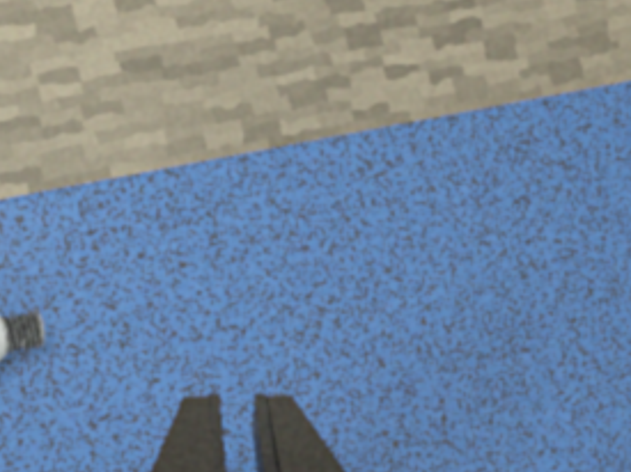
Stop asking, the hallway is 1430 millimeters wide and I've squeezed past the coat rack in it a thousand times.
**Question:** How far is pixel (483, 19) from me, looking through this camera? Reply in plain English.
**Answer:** The camera depth at pixel (483, 19) is 1580 millimeters.

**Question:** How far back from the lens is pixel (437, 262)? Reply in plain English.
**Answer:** Along the camera's viewing axis, pixel (437, 262) is 436 millimeters out.

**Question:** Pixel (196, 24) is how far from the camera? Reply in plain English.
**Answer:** Measured from the camera, pixel (196, 24) is 1387 millimeters away.

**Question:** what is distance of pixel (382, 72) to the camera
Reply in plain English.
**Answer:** Pixel (382, 72) is at a depth of 1501 millimeters.

